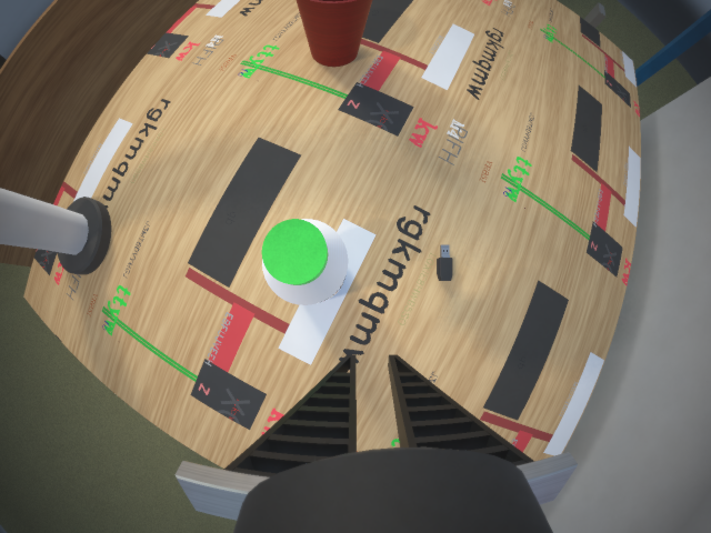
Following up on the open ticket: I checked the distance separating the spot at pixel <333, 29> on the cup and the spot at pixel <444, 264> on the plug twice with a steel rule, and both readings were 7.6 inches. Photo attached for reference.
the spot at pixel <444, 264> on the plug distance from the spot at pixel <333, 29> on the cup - 7.6 inches
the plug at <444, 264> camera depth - 8.2 inches
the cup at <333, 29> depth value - 7 inches
